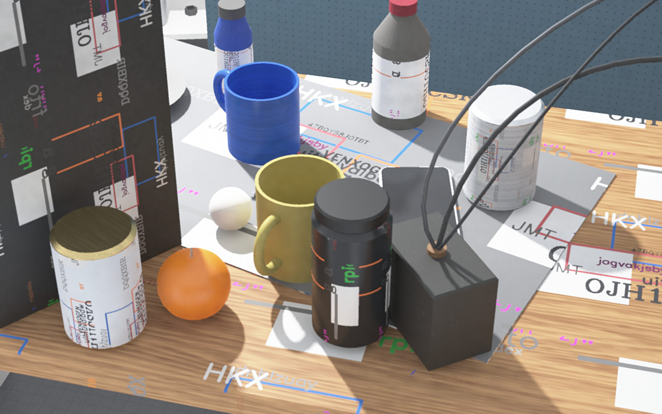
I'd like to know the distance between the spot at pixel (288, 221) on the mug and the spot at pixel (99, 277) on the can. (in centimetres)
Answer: Around 18.3 cm
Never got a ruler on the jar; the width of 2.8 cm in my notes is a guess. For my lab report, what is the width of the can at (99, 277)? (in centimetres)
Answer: Around 7.2 cm
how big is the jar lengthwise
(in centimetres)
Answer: Around 15.2 cm
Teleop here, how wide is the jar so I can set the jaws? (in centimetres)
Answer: Around 6.7 cm
